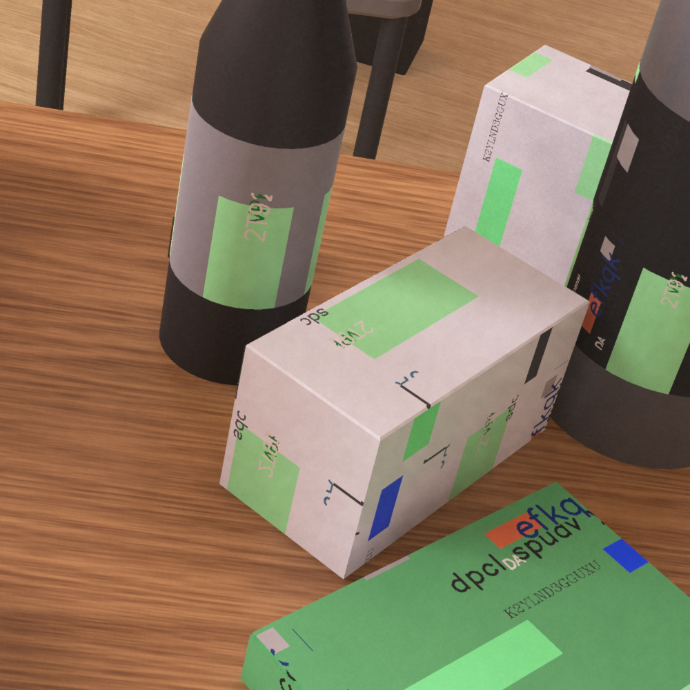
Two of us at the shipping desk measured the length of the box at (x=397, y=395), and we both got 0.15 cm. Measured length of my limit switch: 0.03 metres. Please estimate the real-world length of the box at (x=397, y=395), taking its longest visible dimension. It looks closer to 0.15 metres, so I'd double-check that 0.15 cm.
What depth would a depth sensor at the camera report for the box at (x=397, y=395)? About 0.53 metres
